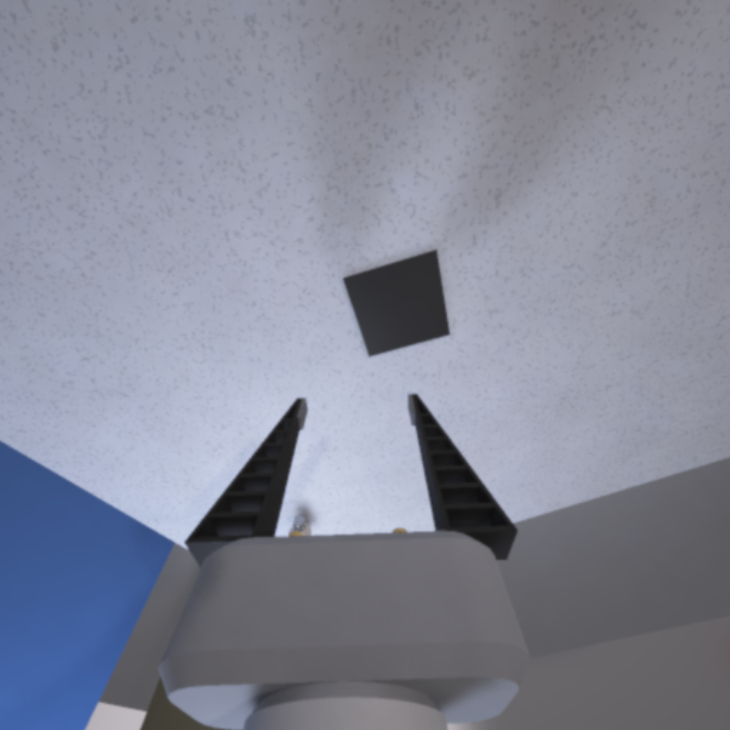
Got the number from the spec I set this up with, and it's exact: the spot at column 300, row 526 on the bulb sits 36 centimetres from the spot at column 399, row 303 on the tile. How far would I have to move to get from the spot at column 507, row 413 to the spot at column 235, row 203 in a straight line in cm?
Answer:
36.9 centimetres
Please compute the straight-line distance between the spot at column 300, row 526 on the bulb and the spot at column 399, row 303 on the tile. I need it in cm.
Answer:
36 centimetres
